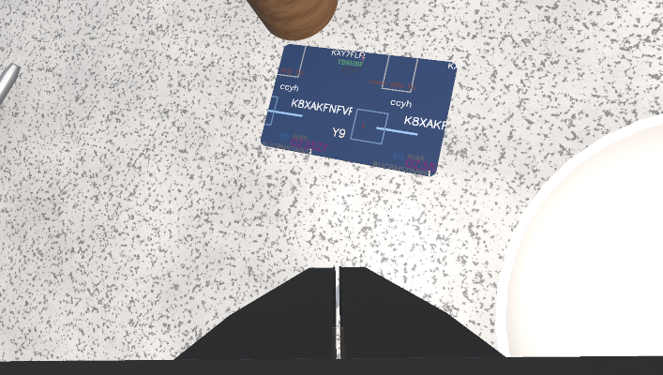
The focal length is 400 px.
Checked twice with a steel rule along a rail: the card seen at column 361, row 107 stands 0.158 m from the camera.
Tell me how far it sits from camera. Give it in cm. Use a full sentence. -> The camera sees the card seen at column 361, row 107 at a depth of 15.8 centimetres.
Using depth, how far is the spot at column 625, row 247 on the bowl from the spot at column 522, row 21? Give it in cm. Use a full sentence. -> A straight line from the spot at column 625, row 247 on the bowl to the spot at column 522, row 21 would be 8.6 centimetres long.
